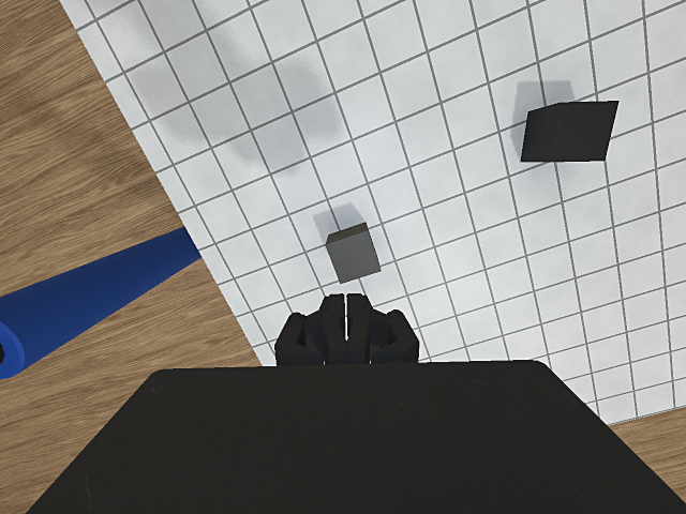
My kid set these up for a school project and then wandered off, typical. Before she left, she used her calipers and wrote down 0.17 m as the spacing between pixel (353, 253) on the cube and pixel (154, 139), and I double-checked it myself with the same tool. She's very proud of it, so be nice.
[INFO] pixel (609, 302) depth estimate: 0.25 m
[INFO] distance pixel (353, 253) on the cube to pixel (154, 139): 0.17 m
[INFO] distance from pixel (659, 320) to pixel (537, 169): 0.177 m
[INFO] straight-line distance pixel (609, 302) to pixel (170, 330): 0.933 m
